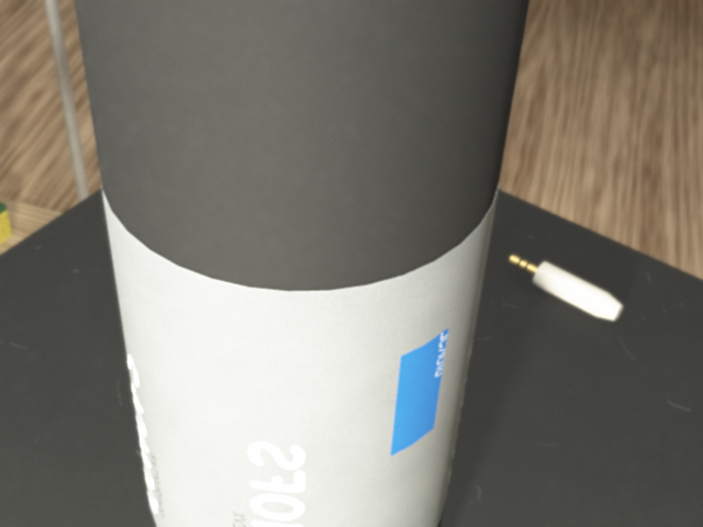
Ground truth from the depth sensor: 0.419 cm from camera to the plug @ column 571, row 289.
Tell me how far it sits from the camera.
It looks closer to 0.419 m, so I'd double-check that 0.419 cm.
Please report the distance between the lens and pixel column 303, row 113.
0.173 m
